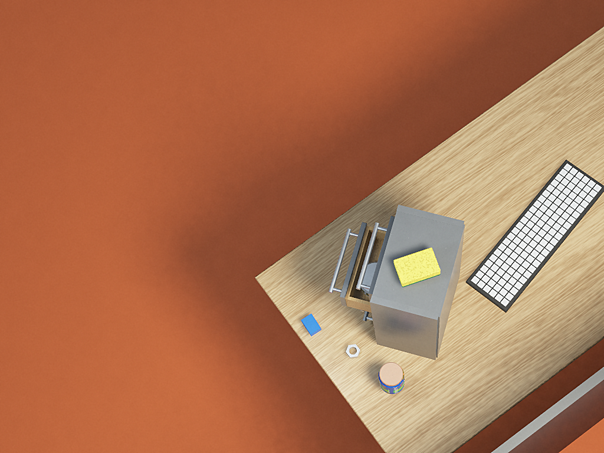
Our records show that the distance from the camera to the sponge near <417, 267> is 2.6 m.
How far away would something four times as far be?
10.4 m
